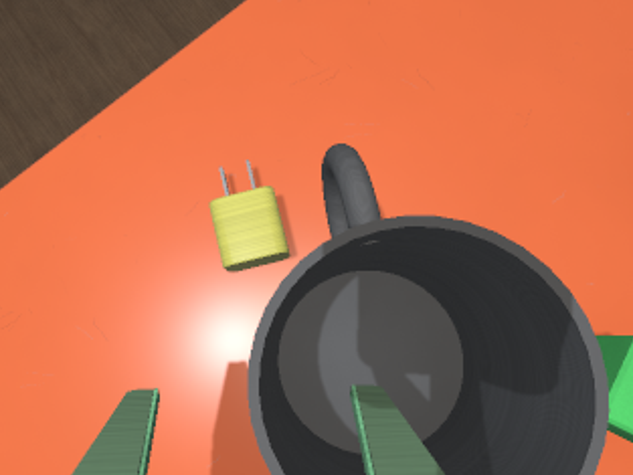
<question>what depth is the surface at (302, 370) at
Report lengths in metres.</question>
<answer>~0.209 m</answer>
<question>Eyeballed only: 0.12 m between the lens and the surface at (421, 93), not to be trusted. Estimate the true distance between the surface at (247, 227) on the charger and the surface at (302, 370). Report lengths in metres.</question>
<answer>~0.069 m</answer>
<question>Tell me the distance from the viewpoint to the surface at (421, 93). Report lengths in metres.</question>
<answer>~0.24 m</answer>
